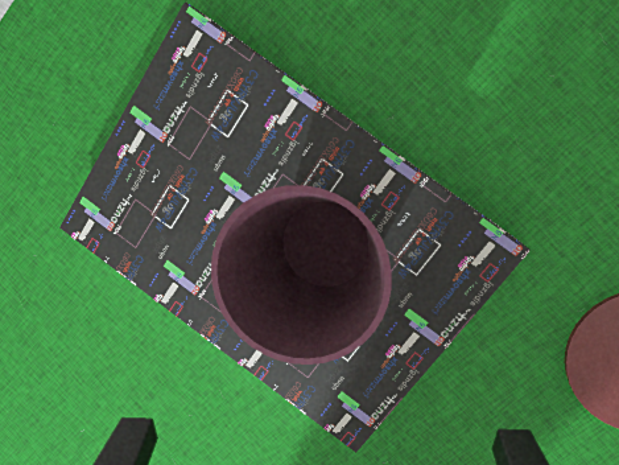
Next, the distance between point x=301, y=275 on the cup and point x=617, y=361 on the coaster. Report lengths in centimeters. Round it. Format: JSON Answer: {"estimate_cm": 20}
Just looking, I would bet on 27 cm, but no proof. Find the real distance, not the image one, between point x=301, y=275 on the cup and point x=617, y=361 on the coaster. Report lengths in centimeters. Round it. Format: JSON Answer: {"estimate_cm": 20}
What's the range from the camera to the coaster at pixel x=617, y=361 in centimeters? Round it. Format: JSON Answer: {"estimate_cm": 28}
